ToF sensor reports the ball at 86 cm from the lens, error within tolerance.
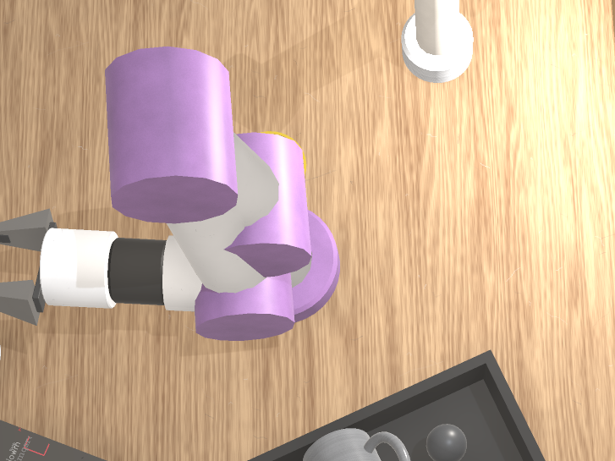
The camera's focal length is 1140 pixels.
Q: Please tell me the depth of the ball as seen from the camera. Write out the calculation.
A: Depth = 86.0 cm (from the question)
There's nothing to calculate: the depth is 86.0 cm.
